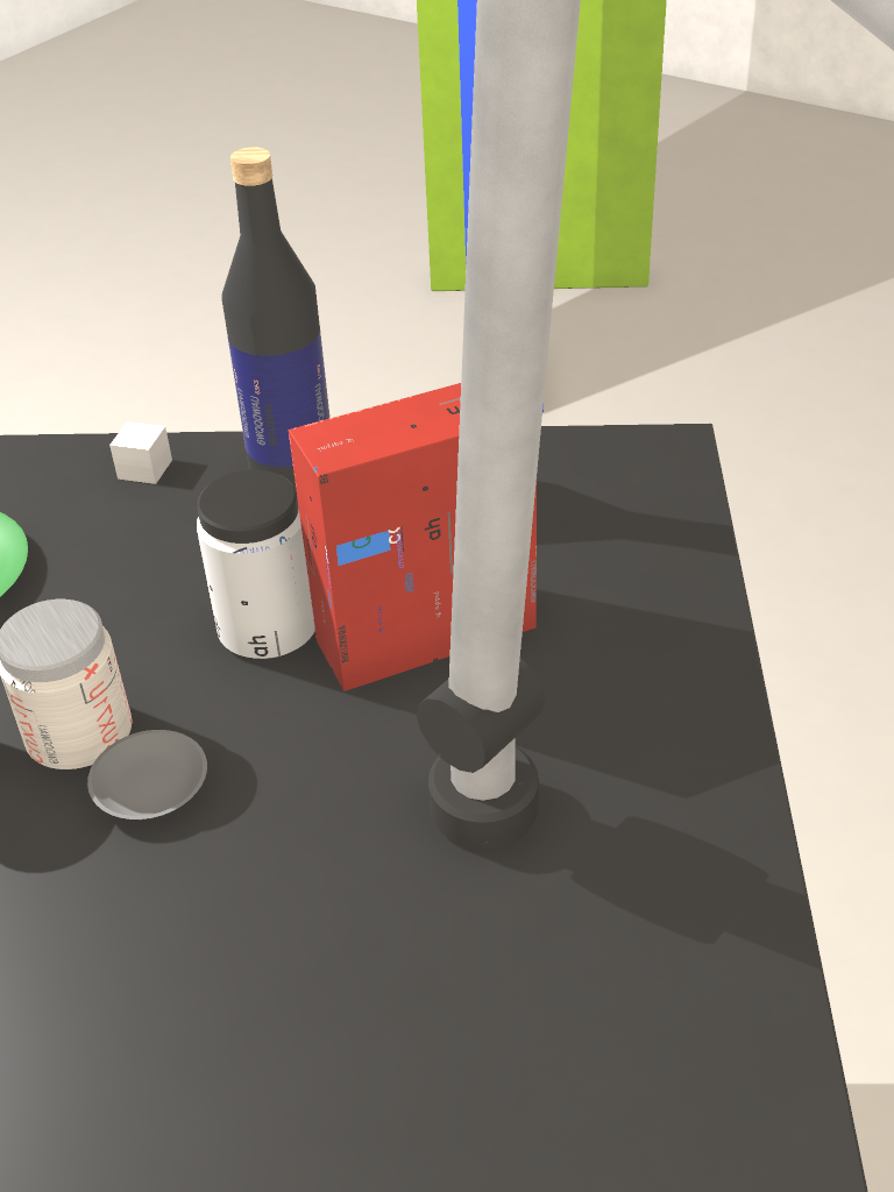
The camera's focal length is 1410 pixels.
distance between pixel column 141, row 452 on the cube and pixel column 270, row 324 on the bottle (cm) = 20.1
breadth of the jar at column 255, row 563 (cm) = 7.4
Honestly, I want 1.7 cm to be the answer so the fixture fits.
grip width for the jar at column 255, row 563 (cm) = 7.4
